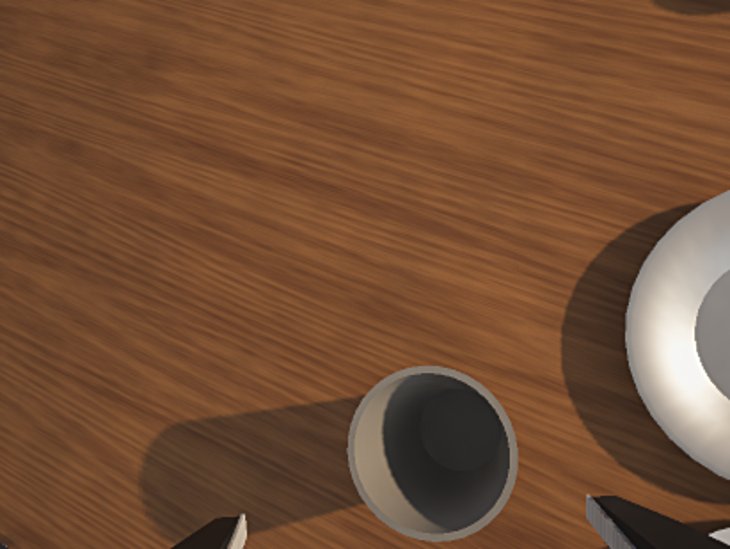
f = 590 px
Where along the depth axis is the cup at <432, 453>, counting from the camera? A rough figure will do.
I'd say 30 cm.
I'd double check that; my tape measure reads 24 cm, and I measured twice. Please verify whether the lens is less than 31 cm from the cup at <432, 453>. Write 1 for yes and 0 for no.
1
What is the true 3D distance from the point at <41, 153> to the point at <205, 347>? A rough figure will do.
15 cm
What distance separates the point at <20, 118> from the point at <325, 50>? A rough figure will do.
19 cm
